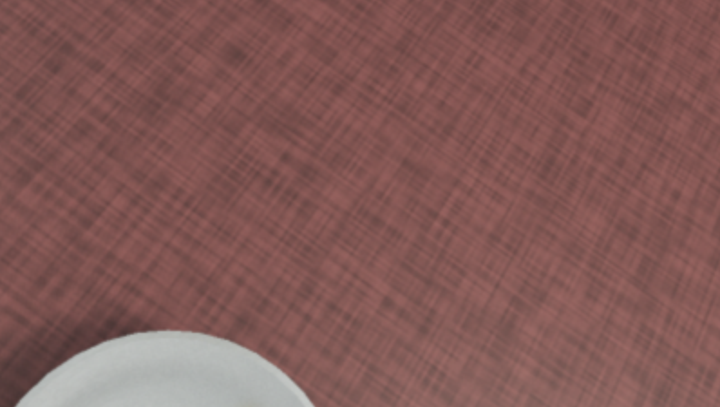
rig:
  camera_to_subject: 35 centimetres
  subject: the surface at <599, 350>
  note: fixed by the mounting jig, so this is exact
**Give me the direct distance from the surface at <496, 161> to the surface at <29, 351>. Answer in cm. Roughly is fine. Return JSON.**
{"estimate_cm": 24}

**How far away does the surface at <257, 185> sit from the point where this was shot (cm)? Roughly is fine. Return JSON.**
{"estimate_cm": 33}

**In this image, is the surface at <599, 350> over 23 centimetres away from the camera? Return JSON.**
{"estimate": true}

